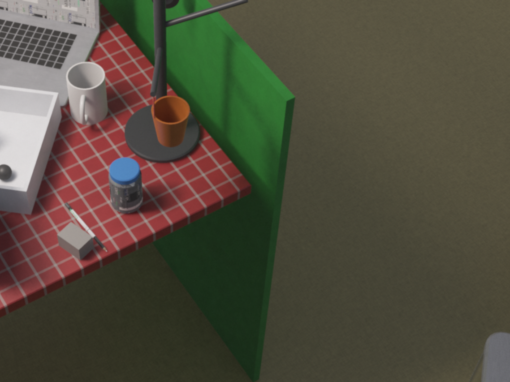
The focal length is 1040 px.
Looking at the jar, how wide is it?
Approx. 0.2 feet
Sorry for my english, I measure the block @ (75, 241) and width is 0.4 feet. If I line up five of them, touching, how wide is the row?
2 feet
